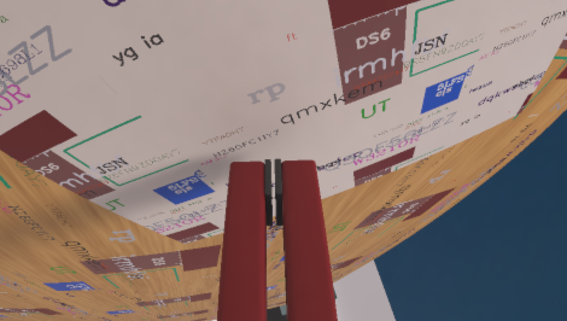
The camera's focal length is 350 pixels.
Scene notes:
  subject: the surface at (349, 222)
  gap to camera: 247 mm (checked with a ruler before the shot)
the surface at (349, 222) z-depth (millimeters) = 247
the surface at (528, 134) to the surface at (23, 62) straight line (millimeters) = 292
